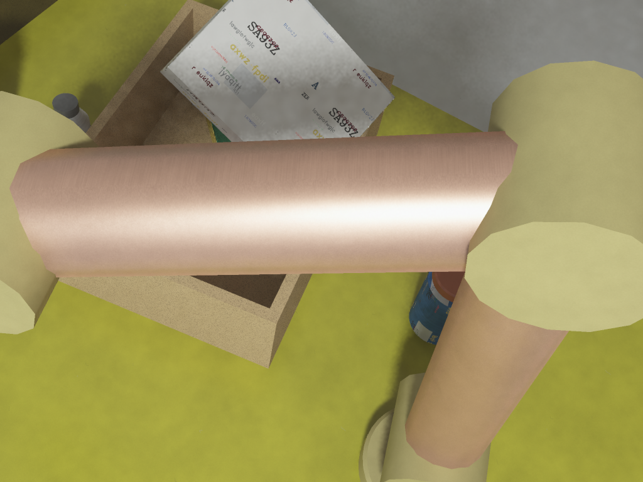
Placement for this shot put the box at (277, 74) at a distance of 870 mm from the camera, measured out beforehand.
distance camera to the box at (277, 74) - 870 mm
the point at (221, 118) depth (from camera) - 855 mm
